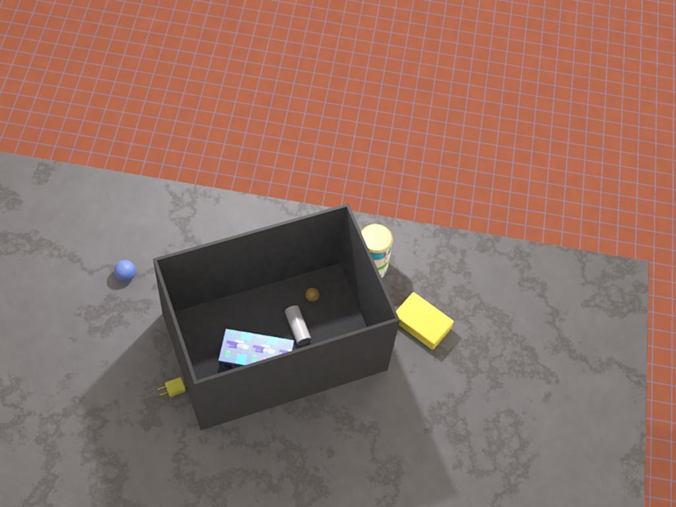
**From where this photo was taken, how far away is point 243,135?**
Close to 3.33 metres.

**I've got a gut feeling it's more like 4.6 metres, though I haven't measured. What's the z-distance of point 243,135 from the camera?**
3.33 metres from the camera.

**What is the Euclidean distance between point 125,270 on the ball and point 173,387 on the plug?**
It's about 0.26 metres.

